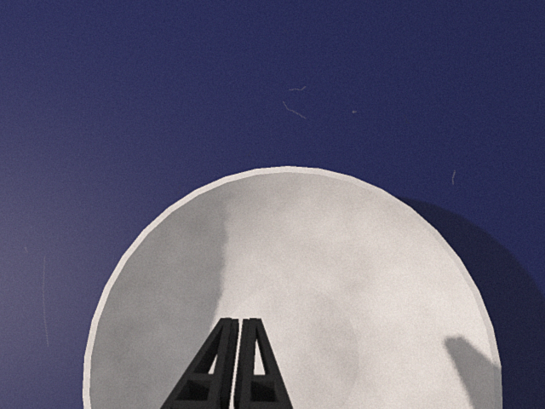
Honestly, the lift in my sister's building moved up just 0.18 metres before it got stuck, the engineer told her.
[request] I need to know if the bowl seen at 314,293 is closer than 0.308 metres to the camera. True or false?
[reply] True
